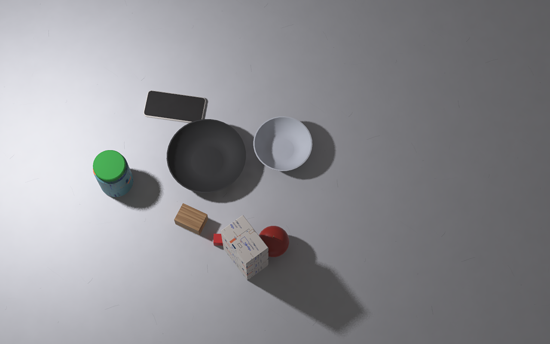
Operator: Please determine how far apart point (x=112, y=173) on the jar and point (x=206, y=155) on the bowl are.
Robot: 0.8 ft
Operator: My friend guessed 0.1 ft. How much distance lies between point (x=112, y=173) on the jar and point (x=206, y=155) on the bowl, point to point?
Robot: 0.8 ft
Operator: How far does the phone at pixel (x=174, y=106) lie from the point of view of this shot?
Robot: 7.4 ft
